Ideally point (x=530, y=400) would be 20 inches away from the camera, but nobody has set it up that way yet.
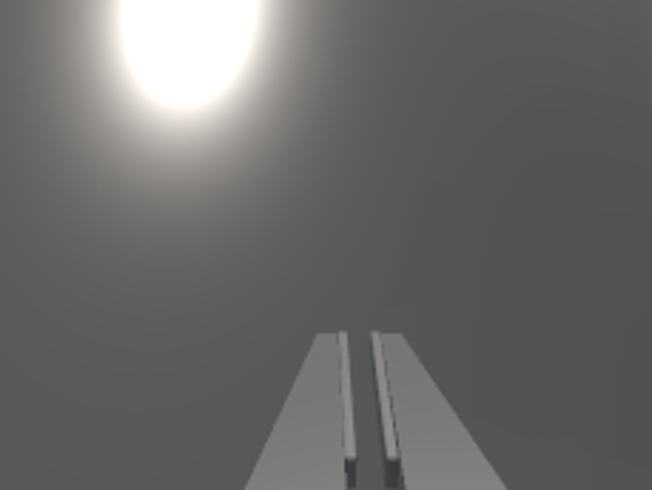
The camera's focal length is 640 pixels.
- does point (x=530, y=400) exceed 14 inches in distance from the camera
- no
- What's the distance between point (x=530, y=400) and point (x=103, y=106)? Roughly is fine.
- 7 inches or so.
